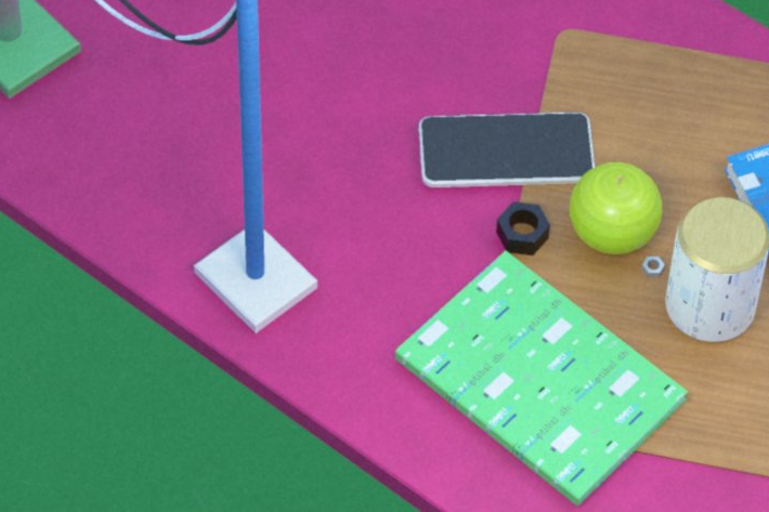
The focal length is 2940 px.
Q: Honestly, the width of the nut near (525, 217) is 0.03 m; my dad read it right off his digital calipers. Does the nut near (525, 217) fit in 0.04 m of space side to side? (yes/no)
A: yes
